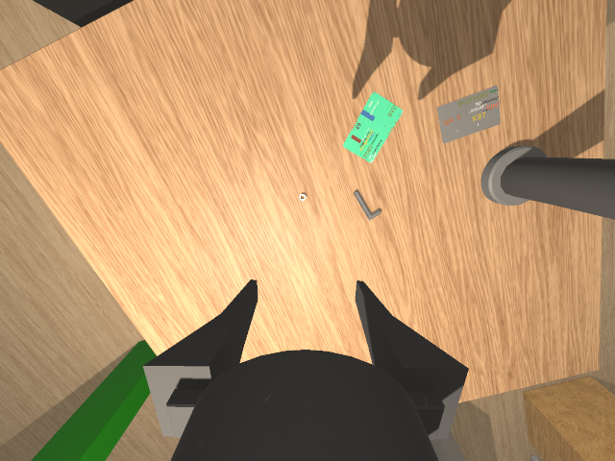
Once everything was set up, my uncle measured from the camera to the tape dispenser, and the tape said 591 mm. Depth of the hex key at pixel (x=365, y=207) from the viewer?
385 mm

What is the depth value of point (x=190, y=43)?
322 mm

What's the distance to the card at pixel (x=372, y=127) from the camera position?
352 mm

